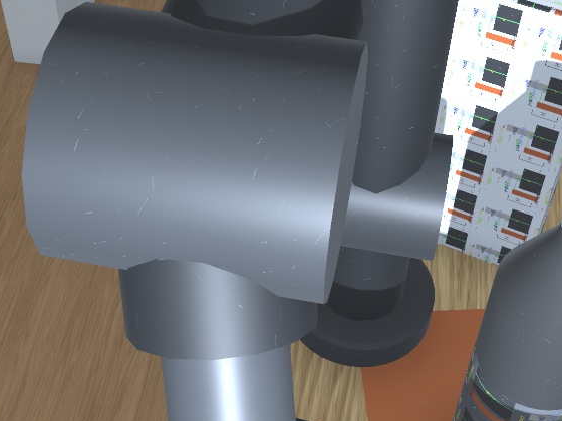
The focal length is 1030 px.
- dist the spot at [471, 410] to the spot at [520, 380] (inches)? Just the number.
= 3.2
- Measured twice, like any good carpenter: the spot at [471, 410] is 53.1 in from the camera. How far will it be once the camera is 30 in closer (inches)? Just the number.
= 23.1
